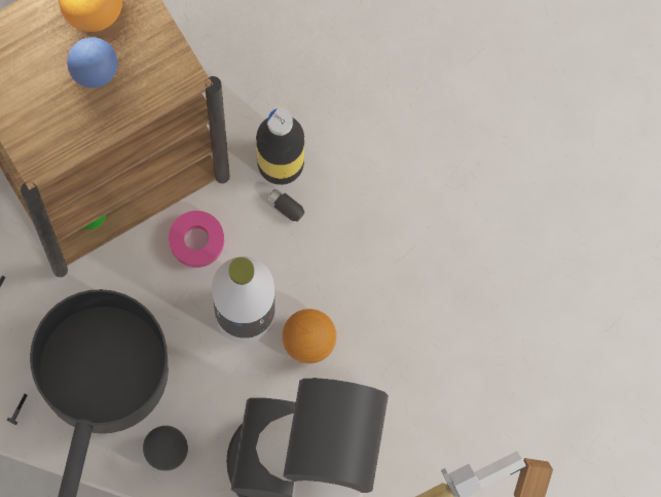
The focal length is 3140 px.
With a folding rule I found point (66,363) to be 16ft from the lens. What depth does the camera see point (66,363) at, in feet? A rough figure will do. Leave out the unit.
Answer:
16
